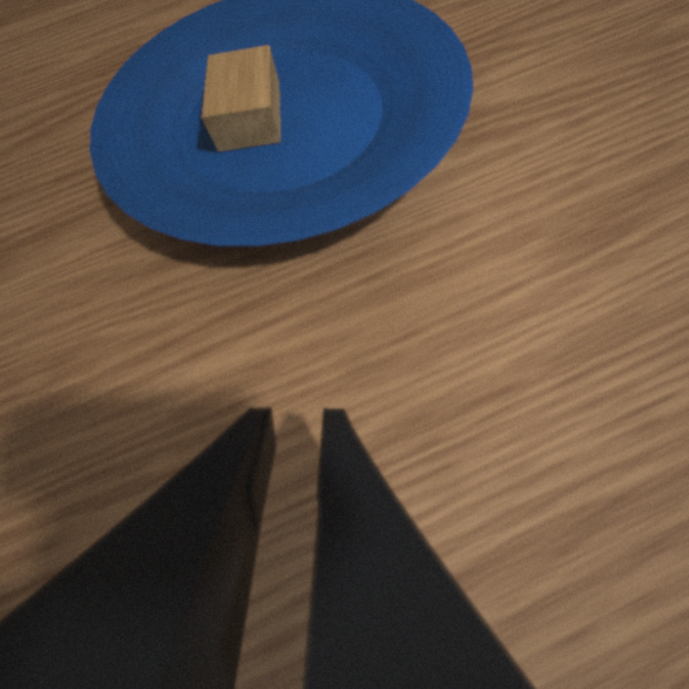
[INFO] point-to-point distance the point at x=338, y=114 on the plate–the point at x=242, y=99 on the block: 3.7 centimetres
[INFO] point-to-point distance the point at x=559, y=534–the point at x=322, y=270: 9.7 centimetres
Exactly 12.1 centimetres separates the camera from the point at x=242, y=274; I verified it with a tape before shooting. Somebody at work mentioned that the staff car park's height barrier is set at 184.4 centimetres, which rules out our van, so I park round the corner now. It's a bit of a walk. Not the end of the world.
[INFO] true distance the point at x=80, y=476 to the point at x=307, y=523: 6.5 centimetres
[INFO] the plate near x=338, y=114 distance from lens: 13.9 centimetres
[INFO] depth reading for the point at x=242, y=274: 12.1 centimetres
